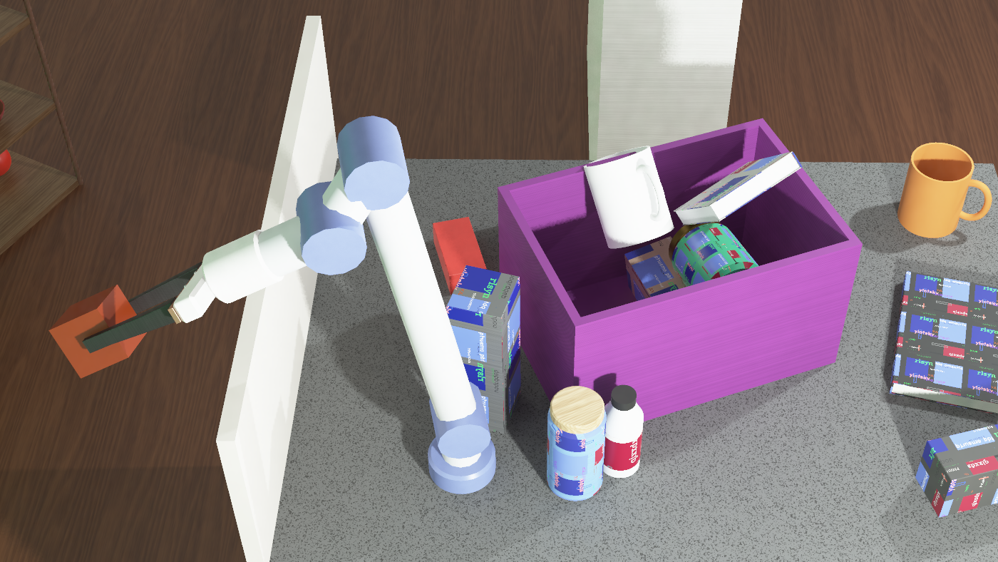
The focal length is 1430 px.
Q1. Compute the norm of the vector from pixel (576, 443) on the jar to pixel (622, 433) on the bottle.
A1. 0.08m

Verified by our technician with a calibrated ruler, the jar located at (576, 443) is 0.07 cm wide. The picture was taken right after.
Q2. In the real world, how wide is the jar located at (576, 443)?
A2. I think there's been a mix-up: it looks like 0.07m, not 0.07 cm.

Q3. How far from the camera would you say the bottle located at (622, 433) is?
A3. 1.72m

